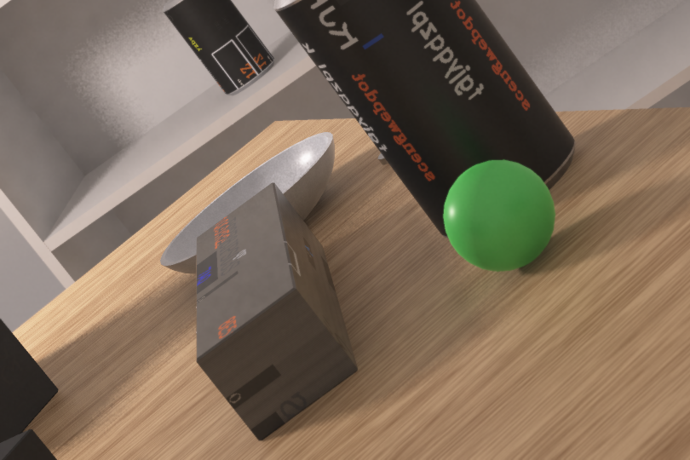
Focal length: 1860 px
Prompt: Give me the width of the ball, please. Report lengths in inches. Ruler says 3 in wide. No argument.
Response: 3 in

